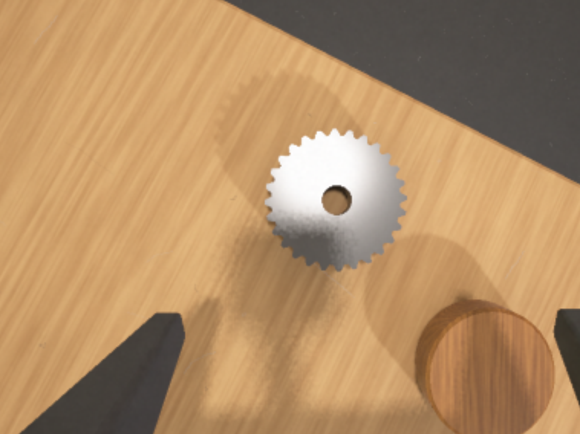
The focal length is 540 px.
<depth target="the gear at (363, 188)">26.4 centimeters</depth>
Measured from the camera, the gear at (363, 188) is 26.4 centimeters away.
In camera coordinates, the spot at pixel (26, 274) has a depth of 29.6 centimeters.
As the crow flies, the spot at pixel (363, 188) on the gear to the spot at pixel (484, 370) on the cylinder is 10.7 centimeters.
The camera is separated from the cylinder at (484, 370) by 25.9 centimeters.
